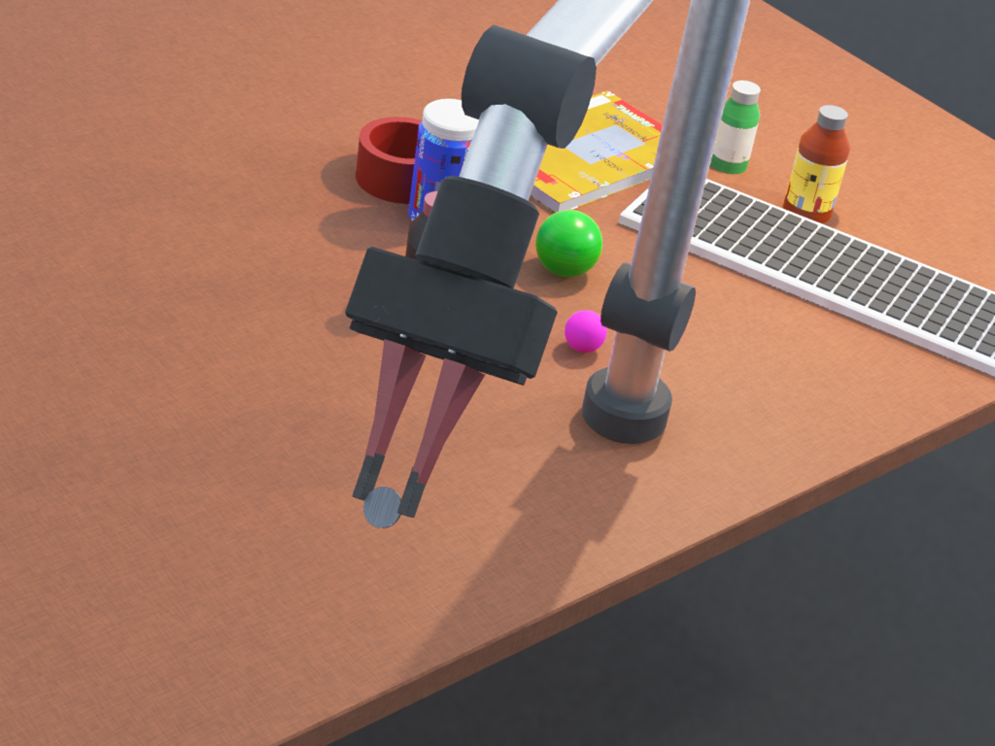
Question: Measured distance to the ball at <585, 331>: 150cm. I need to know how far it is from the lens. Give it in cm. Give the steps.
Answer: Distance from the camera ≈ 150.0 cm (as stated)
No estimate is needed, so the answer is 150.0 cm.
